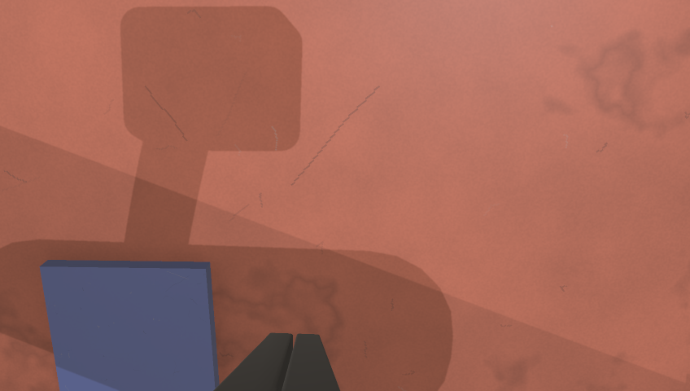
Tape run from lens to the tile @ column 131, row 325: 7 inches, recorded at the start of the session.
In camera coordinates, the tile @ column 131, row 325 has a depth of 7 inches.
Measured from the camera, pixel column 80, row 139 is 6.6 inches away.
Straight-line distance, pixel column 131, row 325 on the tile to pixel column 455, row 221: 3.7 inches.
